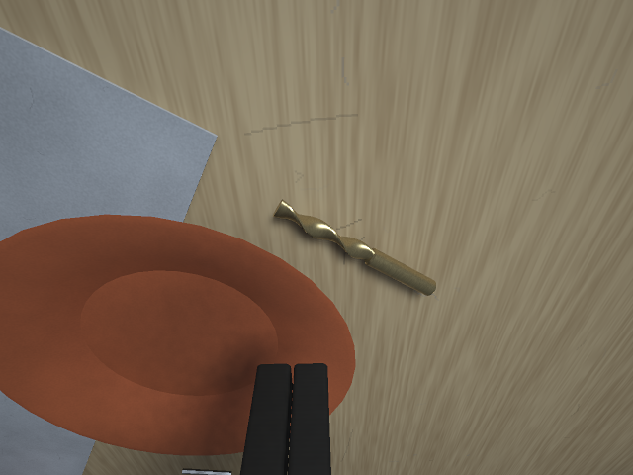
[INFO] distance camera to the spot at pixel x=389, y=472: 0.246 m
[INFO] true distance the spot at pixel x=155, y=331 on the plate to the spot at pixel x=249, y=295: 0.047 m
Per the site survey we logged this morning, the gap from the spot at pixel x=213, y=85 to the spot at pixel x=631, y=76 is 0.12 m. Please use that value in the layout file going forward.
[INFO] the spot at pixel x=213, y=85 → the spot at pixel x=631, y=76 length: 0.12 m
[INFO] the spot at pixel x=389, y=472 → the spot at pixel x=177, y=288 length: 0.218 m
